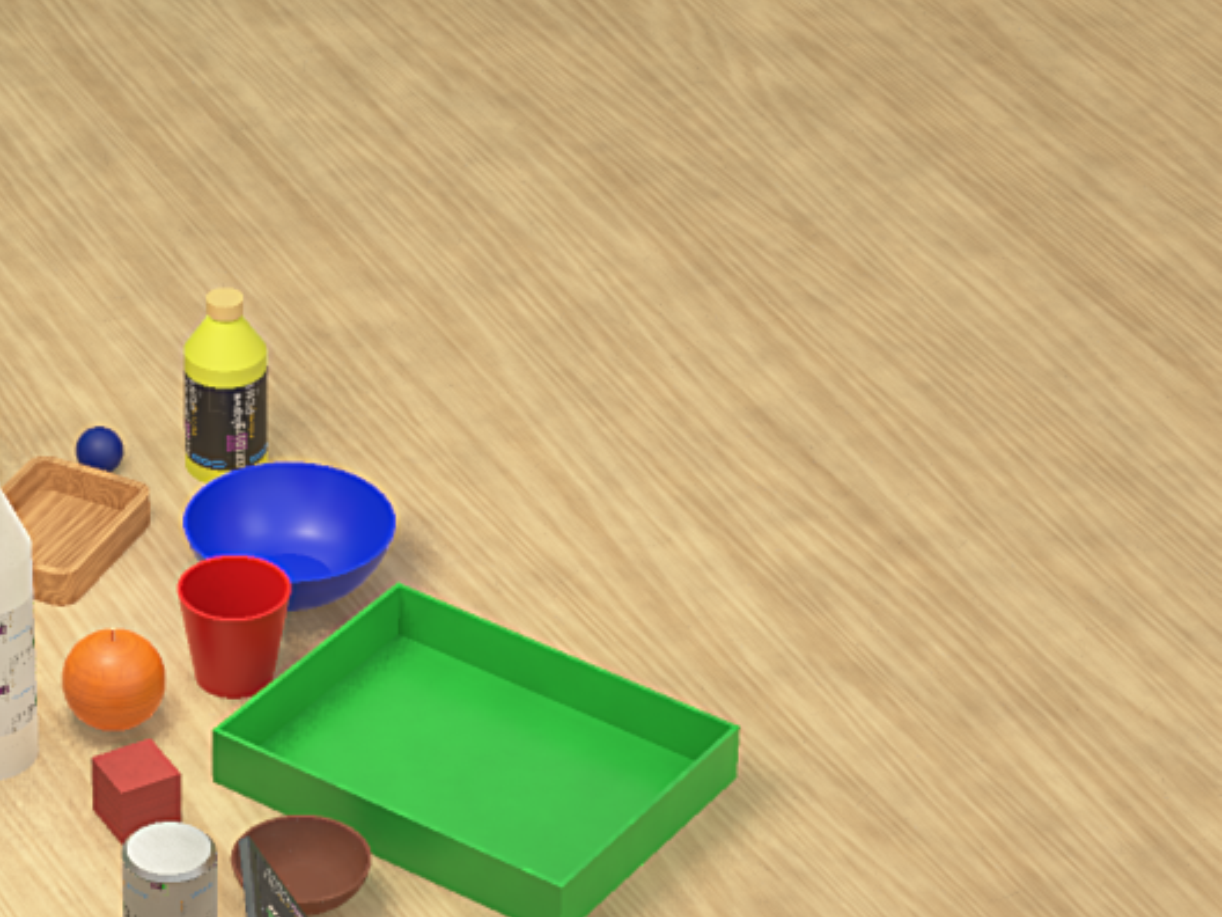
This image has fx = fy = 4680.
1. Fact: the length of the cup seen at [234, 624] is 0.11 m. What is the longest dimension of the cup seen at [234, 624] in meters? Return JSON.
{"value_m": 0.11}
